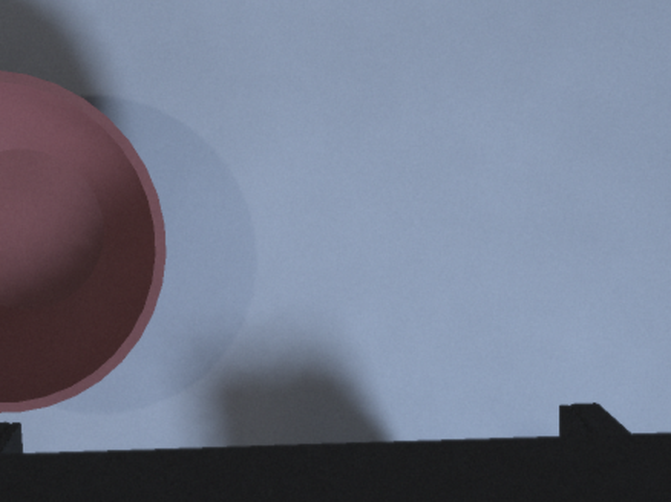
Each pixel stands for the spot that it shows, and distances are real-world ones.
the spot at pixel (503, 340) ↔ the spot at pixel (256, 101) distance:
10.6 cm.
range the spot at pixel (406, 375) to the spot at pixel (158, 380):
7.8 cm.
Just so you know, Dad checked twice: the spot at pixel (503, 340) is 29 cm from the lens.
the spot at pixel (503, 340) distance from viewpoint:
29 cm.
